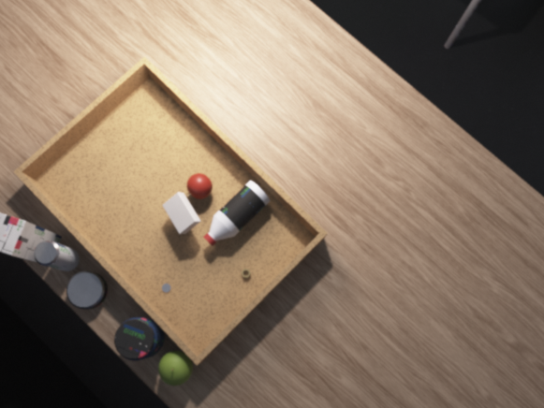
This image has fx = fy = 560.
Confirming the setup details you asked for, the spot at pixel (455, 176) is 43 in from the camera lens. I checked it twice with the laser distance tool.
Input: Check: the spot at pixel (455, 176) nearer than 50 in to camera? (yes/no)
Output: Yes.
